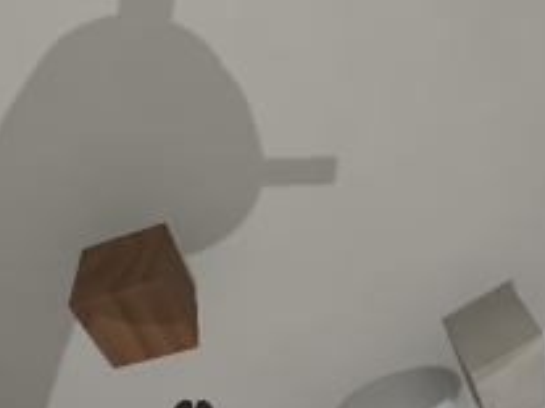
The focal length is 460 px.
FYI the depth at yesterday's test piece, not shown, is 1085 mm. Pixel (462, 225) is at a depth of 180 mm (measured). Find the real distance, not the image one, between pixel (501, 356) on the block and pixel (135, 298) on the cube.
153 mm
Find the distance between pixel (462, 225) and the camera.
180 mm
